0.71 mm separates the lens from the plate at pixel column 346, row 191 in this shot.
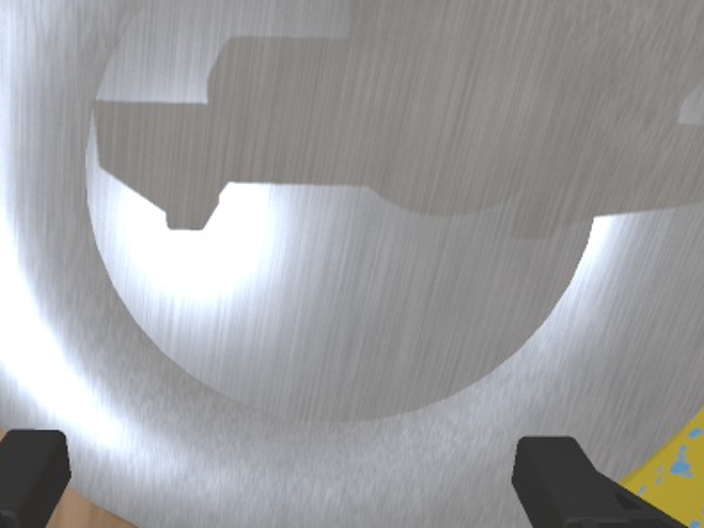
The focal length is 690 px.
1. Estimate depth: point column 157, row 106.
about 193 mm
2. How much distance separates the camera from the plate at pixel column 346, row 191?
That 0.71 mm doesn't fit this picture. I'd estimate 204 mm.
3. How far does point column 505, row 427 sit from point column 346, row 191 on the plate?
about 94 mm
